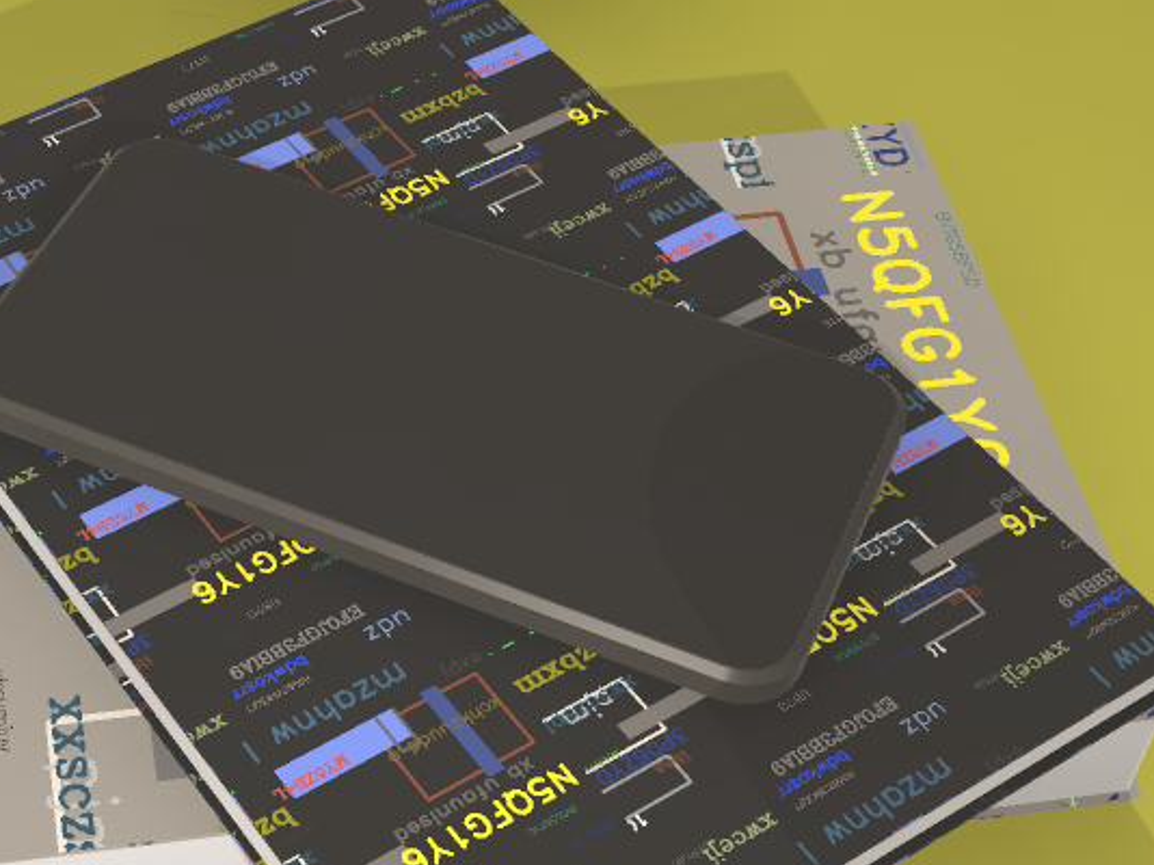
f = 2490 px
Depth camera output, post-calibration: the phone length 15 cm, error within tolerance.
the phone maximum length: 15 cm
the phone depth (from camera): 41 cm
